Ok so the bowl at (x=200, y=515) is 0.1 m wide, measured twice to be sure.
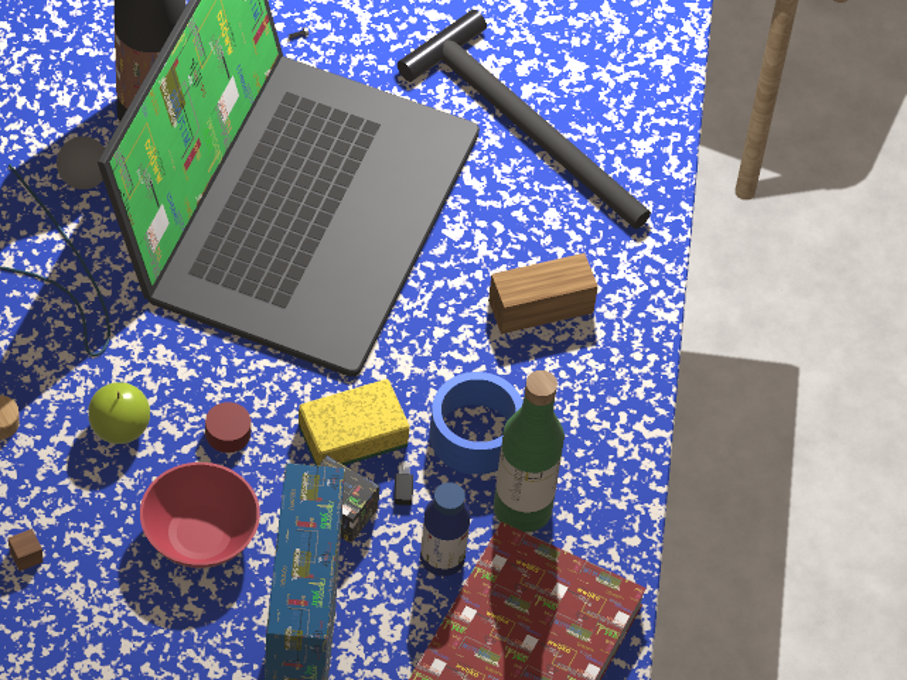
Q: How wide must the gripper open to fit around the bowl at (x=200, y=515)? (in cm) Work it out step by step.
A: Real span: about 10.0 cm (as stated)
No estimate is needed, so the answer is 10.0 cm.
